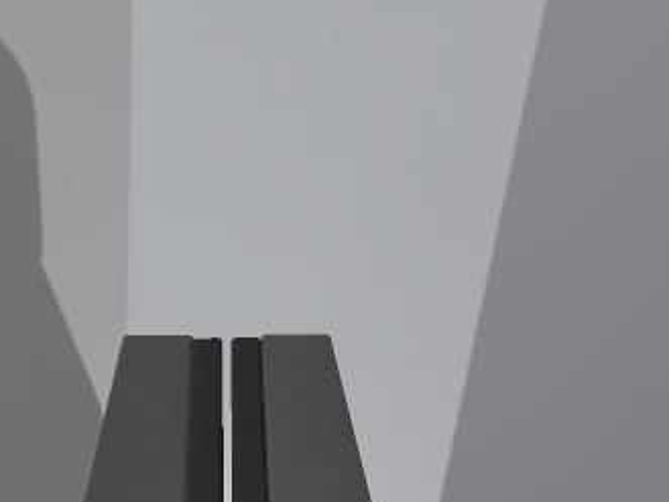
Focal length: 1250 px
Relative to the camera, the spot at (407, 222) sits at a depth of 20.5 centimeters.
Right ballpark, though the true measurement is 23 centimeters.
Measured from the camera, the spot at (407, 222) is 23 centimeters away.
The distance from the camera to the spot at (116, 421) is 10.5 centimeters.
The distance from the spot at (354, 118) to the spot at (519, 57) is 3 centimeters.
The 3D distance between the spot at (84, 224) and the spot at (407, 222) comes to 5.9 centimeters.
